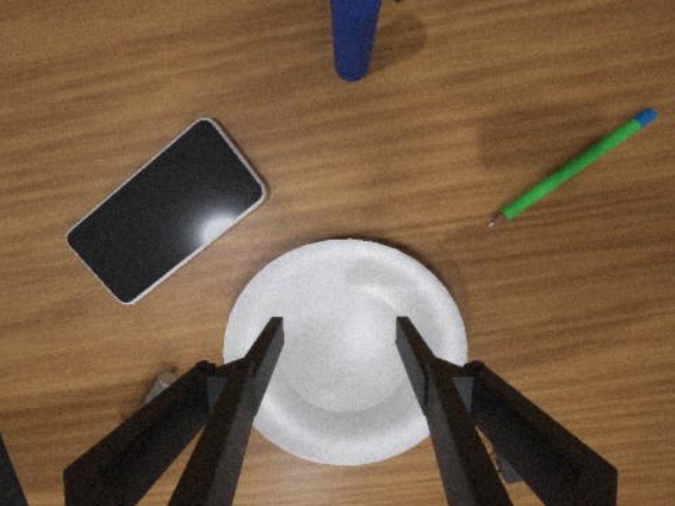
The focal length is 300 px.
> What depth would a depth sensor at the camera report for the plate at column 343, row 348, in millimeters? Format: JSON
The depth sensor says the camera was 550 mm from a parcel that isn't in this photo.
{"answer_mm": 260}
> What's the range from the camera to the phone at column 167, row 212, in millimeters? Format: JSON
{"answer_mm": 238}
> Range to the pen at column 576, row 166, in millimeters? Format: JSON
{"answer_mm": 223}
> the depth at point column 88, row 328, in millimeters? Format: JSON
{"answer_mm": 266}
